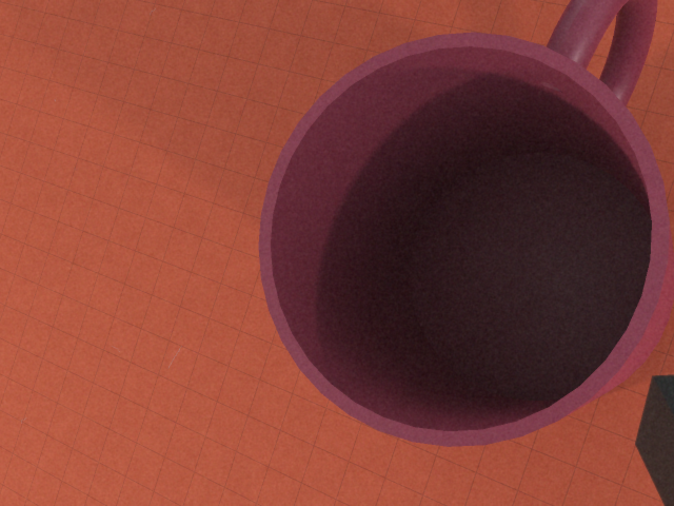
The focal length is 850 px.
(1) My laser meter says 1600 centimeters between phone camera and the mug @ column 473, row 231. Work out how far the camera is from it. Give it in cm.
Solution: It looks closer to 27.9 centimeters, so I'd double-check that 1600 centimeters.
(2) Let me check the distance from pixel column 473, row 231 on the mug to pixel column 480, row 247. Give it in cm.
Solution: about 0.6 centimeters
